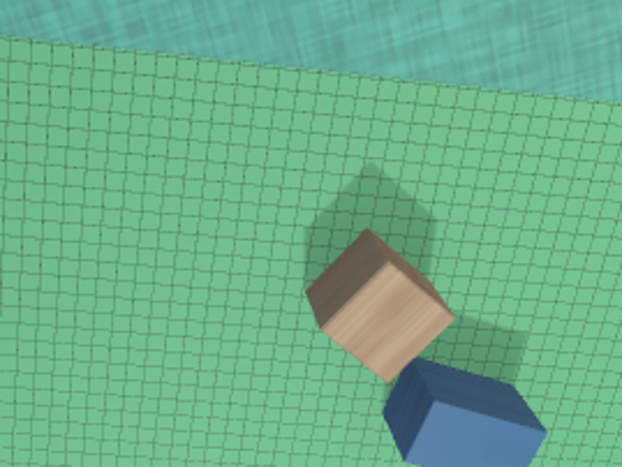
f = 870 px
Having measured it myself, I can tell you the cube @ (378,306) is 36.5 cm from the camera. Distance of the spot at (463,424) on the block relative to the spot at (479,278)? I get 6.7 cm.
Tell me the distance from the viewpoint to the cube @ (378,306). I'll go with the given 36.5 cm.
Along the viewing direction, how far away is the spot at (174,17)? The camera is 34.9 cm from the spot at (174,17).
